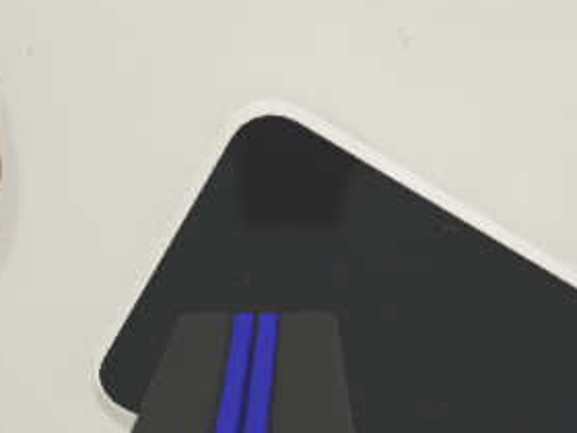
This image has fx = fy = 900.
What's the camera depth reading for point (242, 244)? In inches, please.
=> 6.2 in
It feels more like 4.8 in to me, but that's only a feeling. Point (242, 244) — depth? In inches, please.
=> 6.2 in
